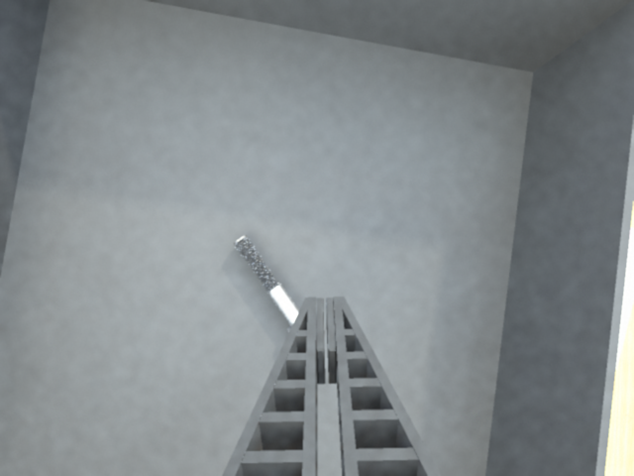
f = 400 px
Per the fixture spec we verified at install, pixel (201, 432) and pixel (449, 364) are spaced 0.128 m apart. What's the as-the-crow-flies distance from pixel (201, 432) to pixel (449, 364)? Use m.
0.128 m.
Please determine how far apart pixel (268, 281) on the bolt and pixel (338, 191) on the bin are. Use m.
0.057 m.
